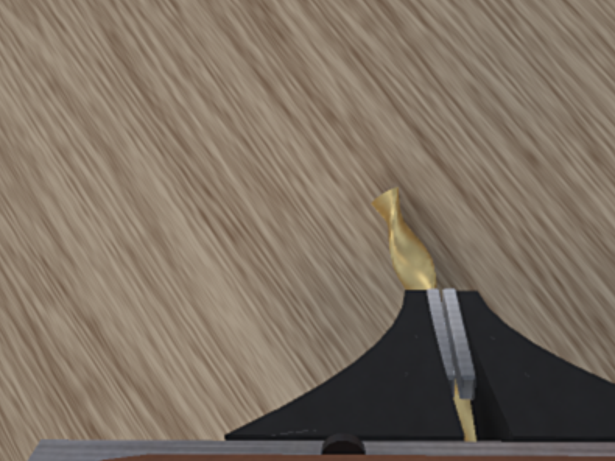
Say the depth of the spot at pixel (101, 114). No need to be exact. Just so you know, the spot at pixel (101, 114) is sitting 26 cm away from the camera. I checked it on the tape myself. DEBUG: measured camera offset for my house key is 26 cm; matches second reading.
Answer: 26 cm
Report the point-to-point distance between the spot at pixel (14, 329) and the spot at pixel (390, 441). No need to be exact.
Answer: 21 cm
